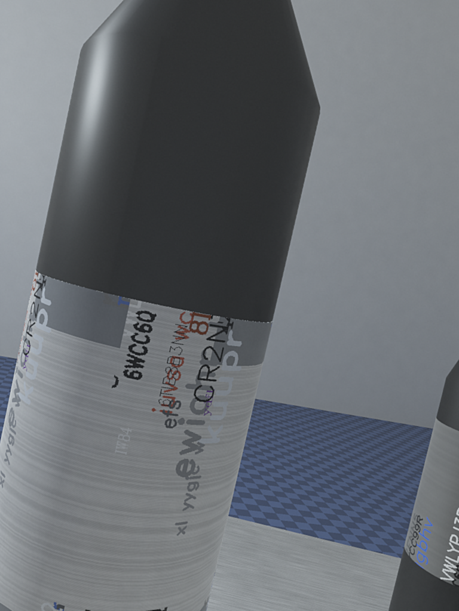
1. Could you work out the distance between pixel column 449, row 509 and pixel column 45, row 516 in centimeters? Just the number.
21
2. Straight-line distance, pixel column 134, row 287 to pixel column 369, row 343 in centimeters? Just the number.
285.2
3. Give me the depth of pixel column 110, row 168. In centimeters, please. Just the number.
17.5
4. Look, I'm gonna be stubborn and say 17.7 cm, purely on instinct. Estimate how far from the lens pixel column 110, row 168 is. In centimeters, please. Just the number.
17.5
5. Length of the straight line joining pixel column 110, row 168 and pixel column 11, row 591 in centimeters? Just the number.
13.7
